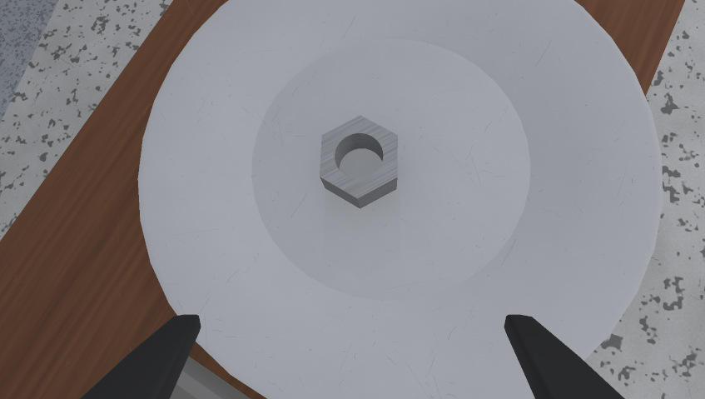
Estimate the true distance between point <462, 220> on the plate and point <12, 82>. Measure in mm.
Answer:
1496
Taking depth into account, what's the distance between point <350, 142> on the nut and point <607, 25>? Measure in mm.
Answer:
166
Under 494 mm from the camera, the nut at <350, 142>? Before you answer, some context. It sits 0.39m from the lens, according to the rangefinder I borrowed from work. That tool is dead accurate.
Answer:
Yes.
